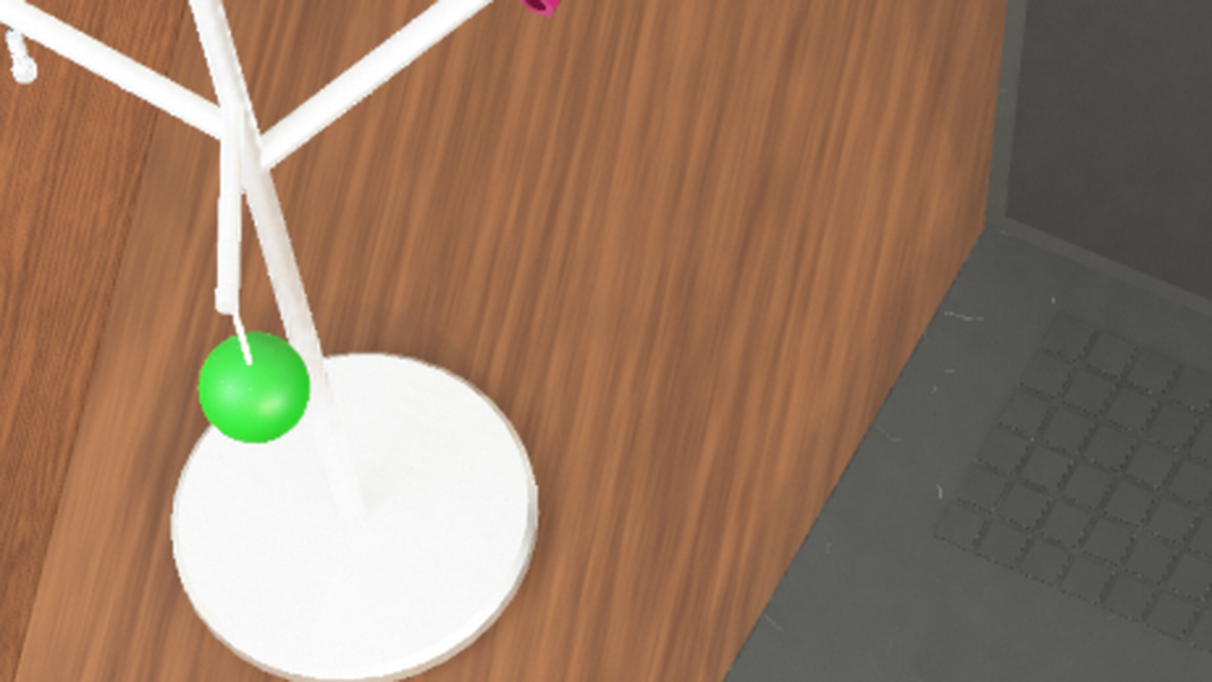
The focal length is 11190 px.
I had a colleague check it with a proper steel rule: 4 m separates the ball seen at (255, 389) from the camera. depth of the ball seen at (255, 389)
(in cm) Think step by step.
Distance from the camera ≈ 400.0 cm, as given
No estimate is needed, so the answer is 400.0 cm.
